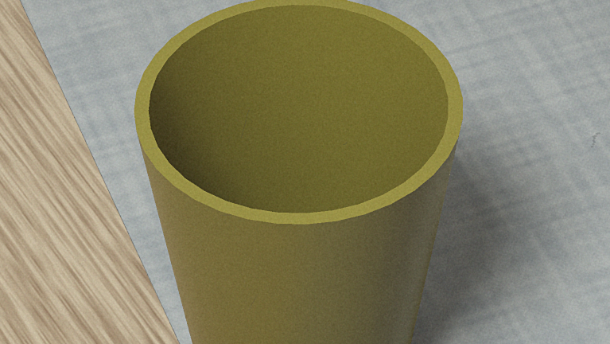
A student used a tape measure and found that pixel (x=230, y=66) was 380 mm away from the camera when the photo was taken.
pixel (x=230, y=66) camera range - 380 mm.
